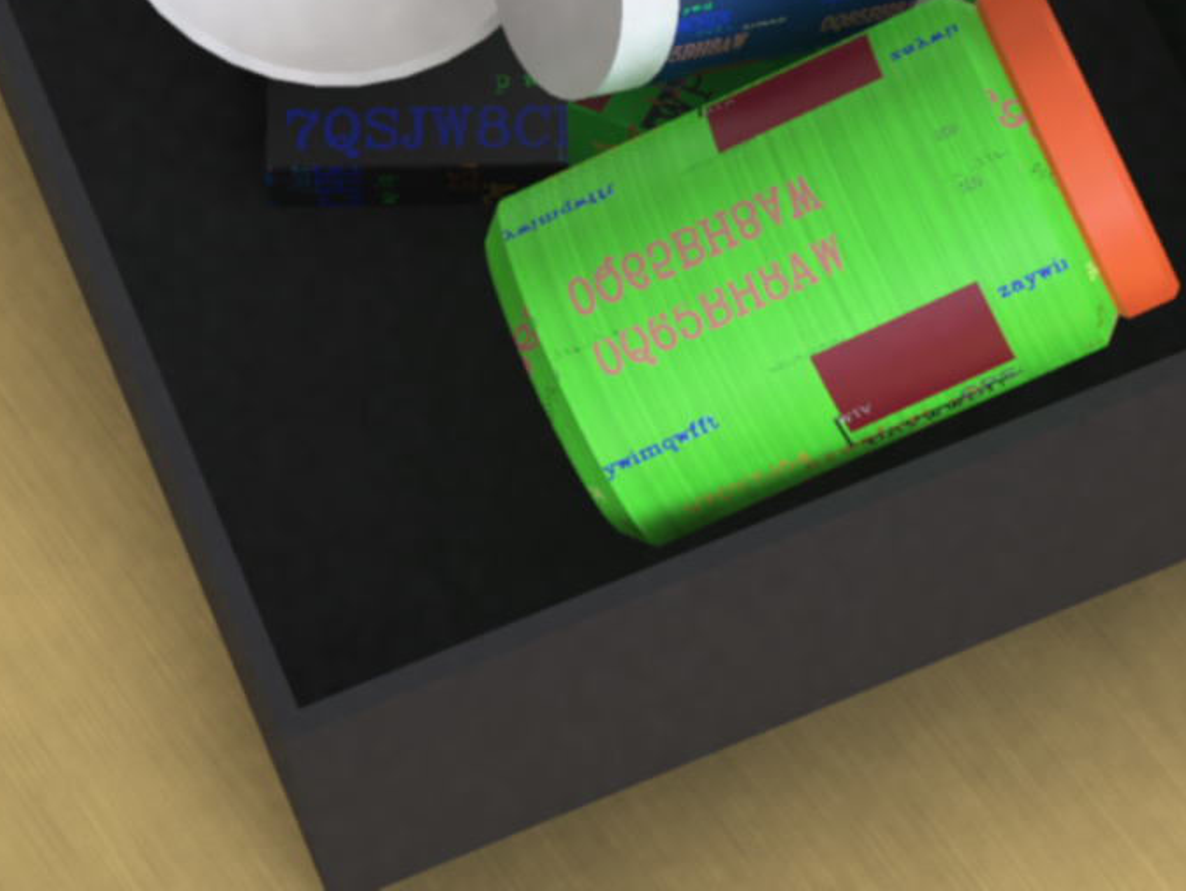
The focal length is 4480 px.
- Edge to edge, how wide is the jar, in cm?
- It's about 8.6 cm across.
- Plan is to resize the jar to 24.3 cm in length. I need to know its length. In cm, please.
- Approximately 13.5 cm.
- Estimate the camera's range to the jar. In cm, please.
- I'd say 97.7 cm.
